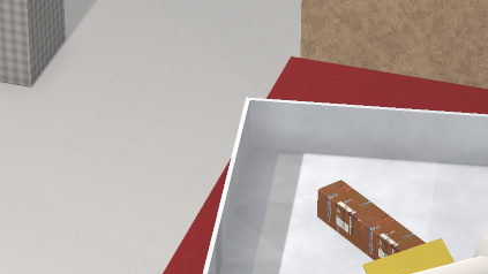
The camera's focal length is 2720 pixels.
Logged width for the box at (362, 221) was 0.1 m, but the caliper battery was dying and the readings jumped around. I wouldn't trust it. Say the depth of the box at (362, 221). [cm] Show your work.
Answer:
Actual size ≈ 5.2 cm
Opposite edges: (351, 242), (377, 208)
Size in pixels = √((377 − 351)² + (242 − 208)²) = 43 px
Distance from the camera = focal length × actual size / size in pixels = 2720 × 5.2 / 43 = 328.9 cm
